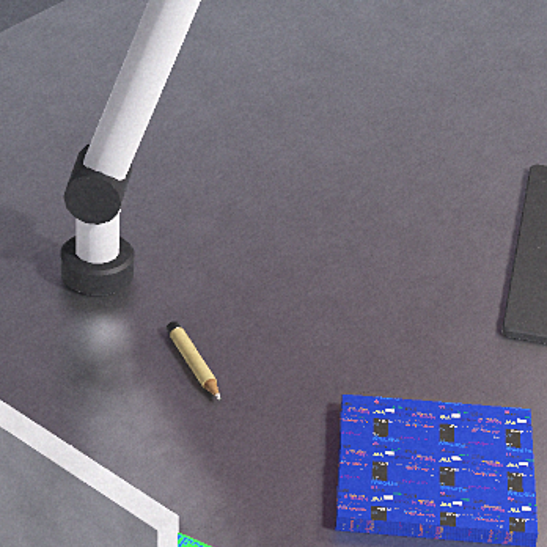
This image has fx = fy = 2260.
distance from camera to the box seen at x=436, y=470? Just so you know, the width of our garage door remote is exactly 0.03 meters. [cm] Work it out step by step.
True span ≈ 20.0 cm
Endpoints: (338, 462), (534, 478)
Span in pixels = sqrt((534 - 338)^2 + (478 - 462)^2) = 197 px
Depth = focal length * true span / span in pixels = 2260 * 20.0 / 197 = 229.4 cm
